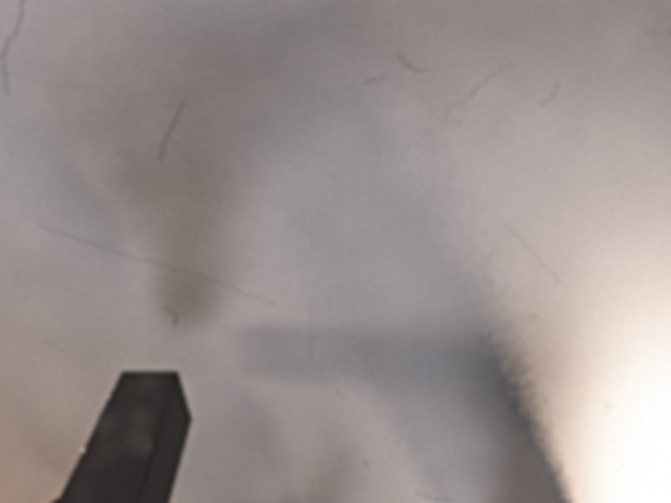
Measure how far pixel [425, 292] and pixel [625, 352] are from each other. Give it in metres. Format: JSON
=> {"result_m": 0.03}
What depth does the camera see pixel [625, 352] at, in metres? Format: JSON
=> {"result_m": 0.132}
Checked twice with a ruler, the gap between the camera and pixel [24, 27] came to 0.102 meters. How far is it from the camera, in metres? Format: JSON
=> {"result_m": 0.102}
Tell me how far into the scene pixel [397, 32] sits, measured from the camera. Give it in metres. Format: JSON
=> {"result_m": 0.098}
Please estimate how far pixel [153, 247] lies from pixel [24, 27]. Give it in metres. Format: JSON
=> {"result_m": 0.033}
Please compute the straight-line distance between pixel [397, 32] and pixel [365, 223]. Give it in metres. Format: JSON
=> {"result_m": 0.028}
